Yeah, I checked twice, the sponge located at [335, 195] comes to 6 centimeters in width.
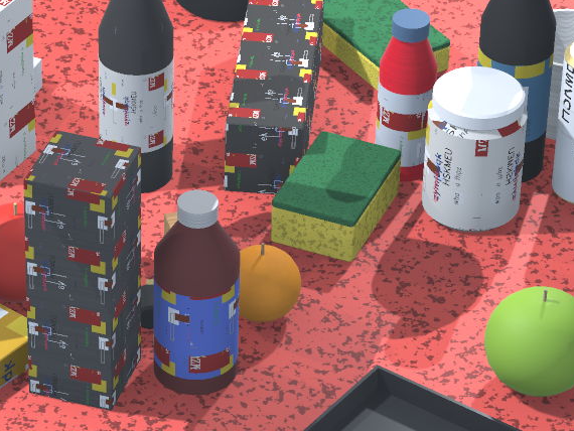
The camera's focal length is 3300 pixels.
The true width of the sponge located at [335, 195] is 6 centimeters.
